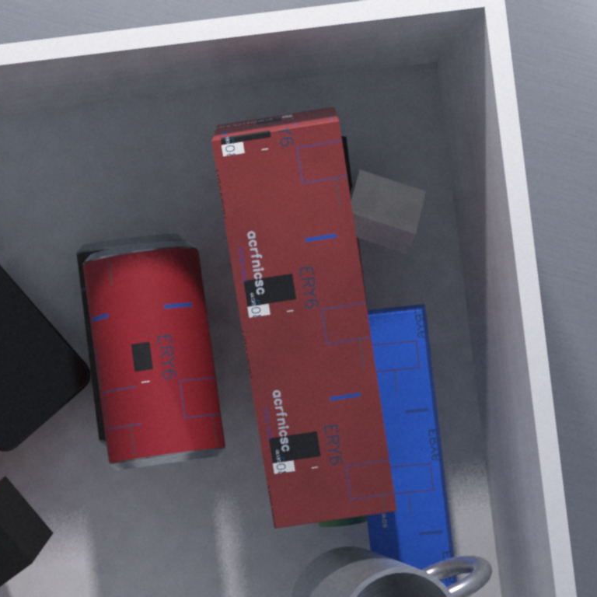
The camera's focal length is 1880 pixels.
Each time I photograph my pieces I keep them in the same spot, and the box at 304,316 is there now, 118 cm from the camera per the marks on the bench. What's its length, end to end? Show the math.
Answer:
Depth ≈ 118.0 cm (from the question)
Opposite edges: (273, 116), (335, 519)
Apparent span = √((335 − 273)² + (519 − 116)²) = 408 px
Physical span = depth × apparent span / focal length = 118.0 × 408 / 1880 = 25.6 cm
